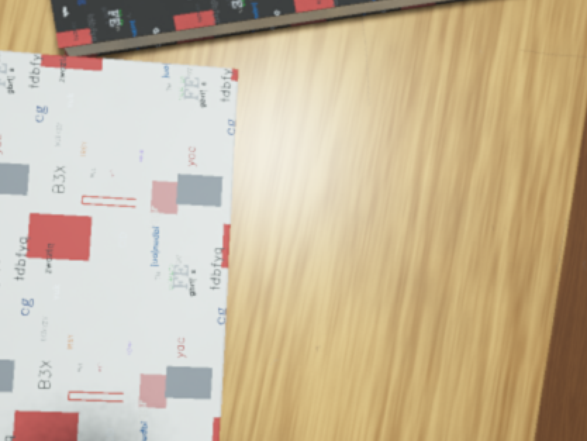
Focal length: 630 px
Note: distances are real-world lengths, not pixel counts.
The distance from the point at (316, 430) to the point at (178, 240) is 0.123 m.
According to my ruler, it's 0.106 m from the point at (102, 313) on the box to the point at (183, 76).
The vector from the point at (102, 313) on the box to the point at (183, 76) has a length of 0.106 m.
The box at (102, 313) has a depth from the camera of 0.253 m.
